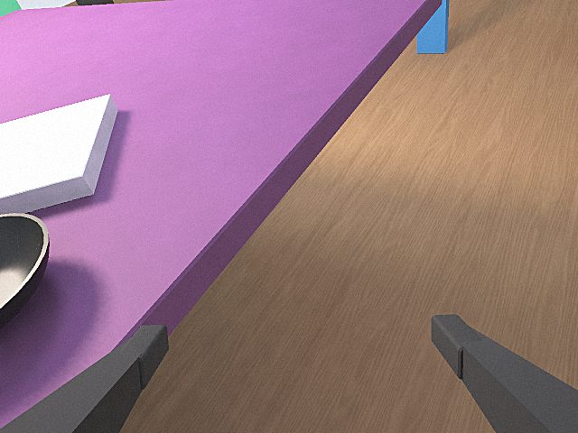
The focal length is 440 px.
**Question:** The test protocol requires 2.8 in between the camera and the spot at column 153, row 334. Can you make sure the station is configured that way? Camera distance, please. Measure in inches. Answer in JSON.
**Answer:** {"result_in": 4.8}

